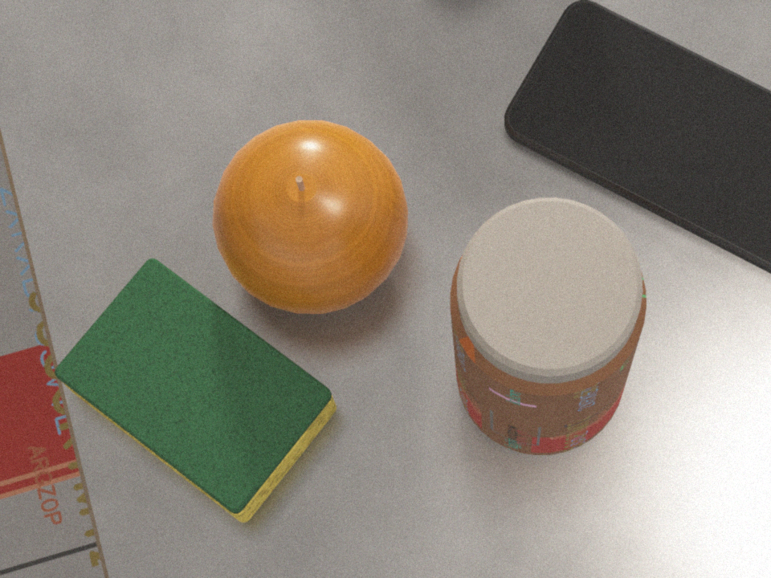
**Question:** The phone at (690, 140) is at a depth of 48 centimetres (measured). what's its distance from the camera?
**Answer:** 48 centimetres.

